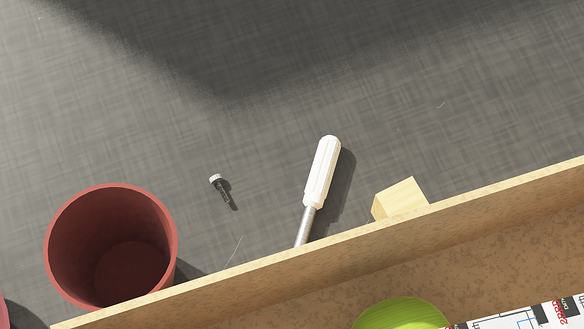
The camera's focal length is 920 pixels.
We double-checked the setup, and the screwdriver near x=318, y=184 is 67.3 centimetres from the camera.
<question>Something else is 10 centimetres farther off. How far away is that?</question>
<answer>77.3 centimetres</answer>
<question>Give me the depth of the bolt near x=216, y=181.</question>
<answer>68.3 centimetres</answer>
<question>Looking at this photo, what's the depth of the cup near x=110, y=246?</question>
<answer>66.6 centimetres</answer>
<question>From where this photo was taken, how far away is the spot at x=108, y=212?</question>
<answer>62.5 centimetres</answer>
